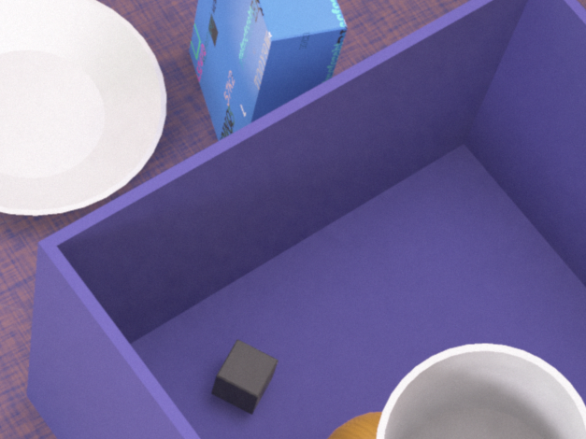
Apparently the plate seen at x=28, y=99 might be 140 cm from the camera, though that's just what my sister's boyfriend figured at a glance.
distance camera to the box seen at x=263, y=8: 94 cm
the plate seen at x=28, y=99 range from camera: 106 cm
